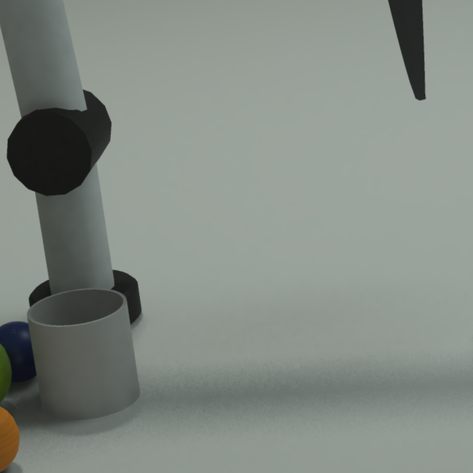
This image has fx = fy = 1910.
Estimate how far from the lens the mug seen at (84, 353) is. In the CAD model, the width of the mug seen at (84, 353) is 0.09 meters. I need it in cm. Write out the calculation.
True size ≈ 9.0 cm (given)
Endpoints: (34, 361), (133, 346)
Size in pixels = sqrt((133 - 34)^2 + (361 - 346)^2) = 100 px
Depth = focal length * true size / size in pixels = 1910 * 9.0 / 100 = 171.9 cm
